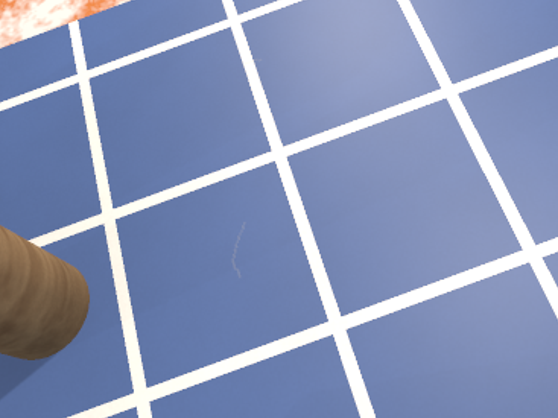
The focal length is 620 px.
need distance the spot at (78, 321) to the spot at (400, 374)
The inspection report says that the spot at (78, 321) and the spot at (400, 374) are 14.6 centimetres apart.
14.6 centimetres
